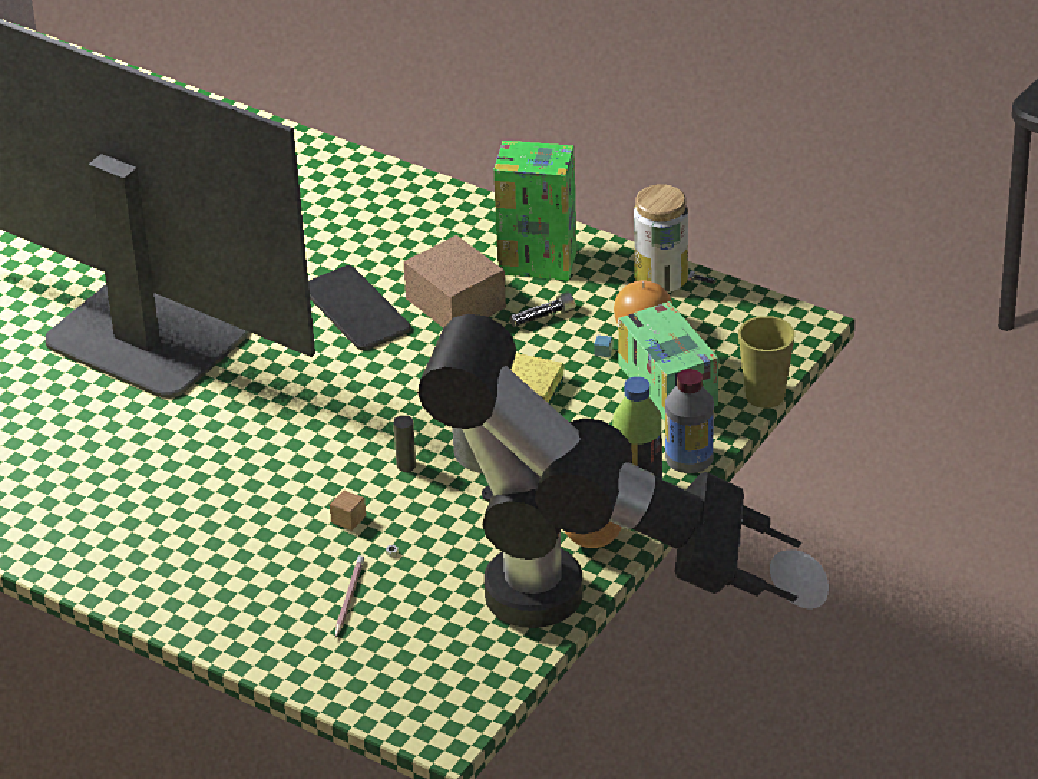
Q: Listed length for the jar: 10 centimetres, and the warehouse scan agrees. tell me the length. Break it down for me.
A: Physical size = 10.0 cm (given)
Answer: 10.0 cm
